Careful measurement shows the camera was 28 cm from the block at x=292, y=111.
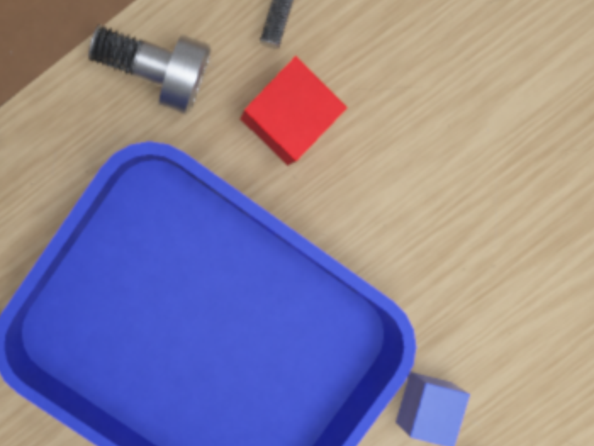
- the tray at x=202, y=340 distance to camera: 30 cm
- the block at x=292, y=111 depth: 28 cm
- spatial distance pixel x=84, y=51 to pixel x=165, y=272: 9 cm
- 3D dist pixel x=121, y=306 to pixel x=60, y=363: 3 cm
